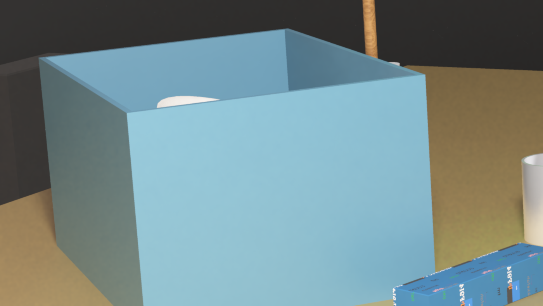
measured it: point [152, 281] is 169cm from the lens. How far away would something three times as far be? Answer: 507cm
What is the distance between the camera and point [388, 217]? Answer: 176cm
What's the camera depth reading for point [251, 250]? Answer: 172cm
